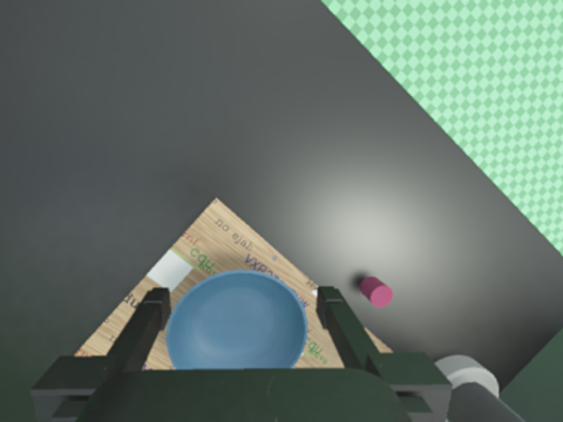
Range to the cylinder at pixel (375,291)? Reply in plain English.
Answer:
The scene depth at the cylinder at pixel (375,291) is 29.2 cm.
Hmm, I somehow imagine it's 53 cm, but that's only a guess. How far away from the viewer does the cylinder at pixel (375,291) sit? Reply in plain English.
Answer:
The cylinder at pixel (375,291) is at a depth of 29.2 cm.
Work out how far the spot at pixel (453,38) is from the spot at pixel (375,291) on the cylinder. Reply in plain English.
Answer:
Measured in 3D, the distance from the spot at pixel (375,291) on the cylinder to the spot at pixel (453,38) is 126.9 cm.
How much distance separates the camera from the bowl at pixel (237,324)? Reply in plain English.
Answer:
The bowl at pixel (237,324) has a depth from the camera of 27.9 cm.
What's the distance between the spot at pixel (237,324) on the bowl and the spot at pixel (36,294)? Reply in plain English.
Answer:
A string stretched from the spot at pixel (237,324) on the bowl to the spot at pixel (36,294) would measure 19 cm.
